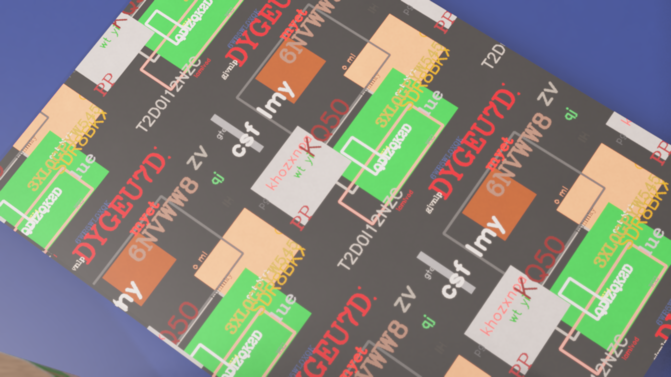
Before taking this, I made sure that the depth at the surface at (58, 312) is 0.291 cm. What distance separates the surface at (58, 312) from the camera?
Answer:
That 0.291 cm doesn't fit this picture. I'd estimate 0.291 m.
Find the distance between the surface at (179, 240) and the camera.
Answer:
Maybe 0.28 m.
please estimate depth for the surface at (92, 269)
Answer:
That's 0.28 m.
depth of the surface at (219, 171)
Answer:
About 0.285 m.
